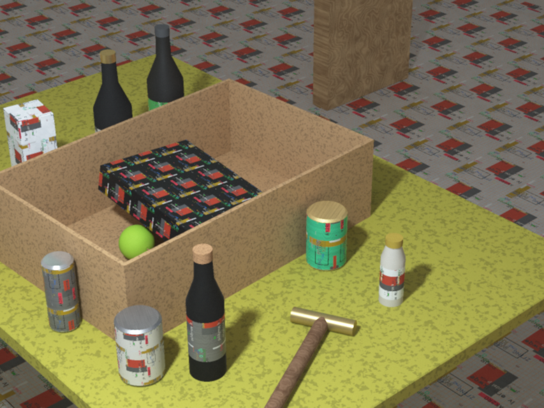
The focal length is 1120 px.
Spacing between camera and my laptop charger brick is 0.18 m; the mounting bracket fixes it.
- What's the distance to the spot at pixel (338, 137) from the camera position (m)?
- Around 2.18 m
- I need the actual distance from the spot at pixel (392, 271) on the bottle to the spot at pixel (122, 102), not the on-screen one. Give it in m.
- Around 0.65 m
